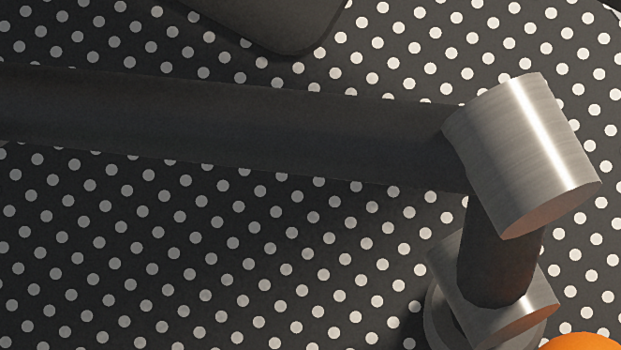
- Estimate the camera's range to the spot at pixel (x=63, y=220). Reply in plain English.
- It's 6.2 ft away.
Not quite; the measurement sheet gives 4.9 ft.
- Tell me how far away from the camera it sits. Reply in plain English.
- It's 4.9 ft away.
